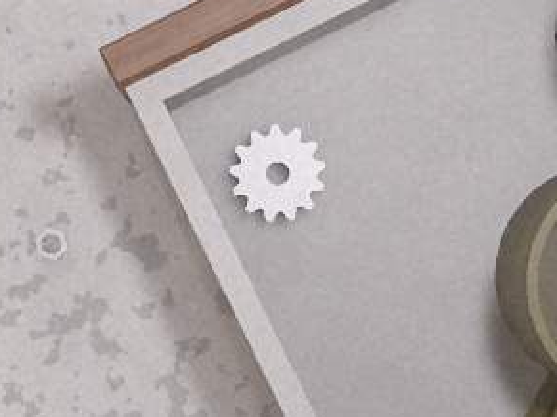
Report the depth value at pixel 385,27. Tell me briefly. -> 99cm.
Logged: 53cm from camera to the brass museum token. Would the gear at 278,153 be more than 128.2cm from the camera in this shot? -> no
